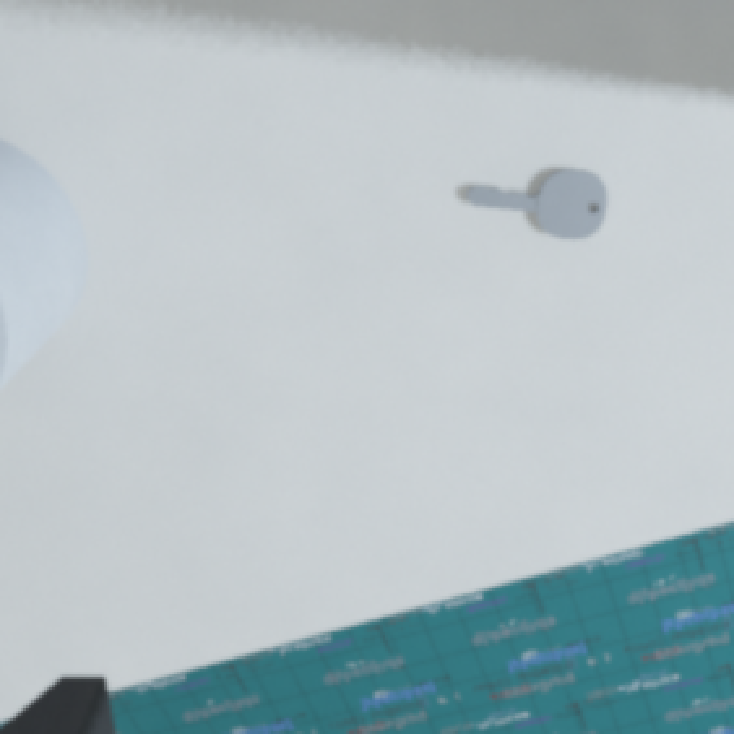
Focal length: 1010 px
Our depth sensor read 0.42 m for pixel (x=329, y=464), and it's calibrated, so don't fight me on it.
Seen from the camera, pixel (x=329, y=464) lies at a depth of 0.42 m.
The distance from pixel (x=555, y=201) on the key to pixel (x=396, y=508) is 0.15 m.
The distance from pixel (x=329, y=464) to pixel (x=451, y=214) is 0.12 m.
